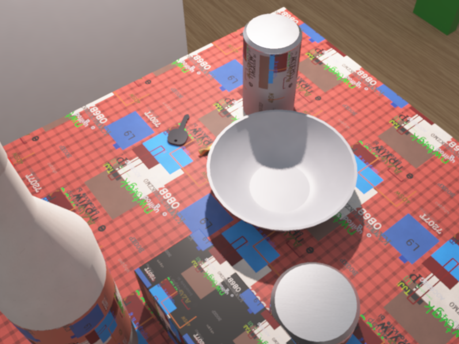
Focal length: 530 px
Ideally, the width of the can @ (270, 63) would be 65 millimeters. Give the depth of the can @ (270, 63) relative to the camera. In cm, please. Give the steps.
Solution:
Actual span ≈ 6.3 cm
Edge pixels: (243, 64), (298, 65)
Span in the image = √((298 − 243)² + (65 − 64)²) = 55 px
Depth = focal length × actual span ÷ span in the image = 530 × 6.3 ÷ 55 = 60.7 cm
